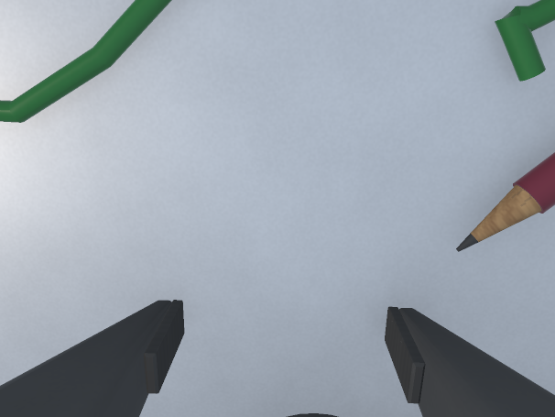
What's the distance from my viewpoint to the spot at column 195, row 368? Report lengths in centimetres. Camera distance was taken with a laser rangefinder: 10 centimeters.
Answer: 10
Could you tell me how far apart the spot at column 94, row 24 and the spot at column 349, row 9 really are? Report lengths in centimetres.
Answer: 4.8
